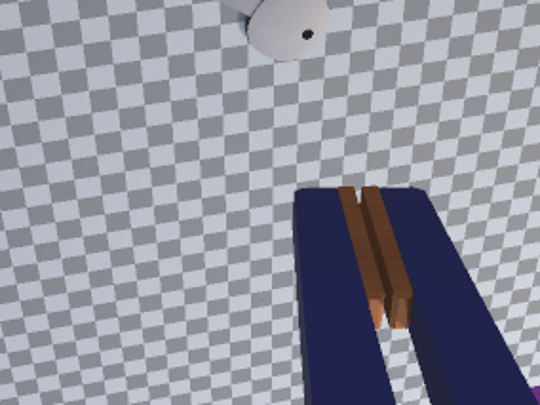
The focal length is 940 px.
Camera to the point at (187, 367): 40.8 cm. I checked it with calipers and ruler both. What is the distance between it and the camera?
The stated value is 40.8 cm.

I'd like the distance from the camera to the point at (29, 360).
The camera is 38 cm from the point at (29, 360).

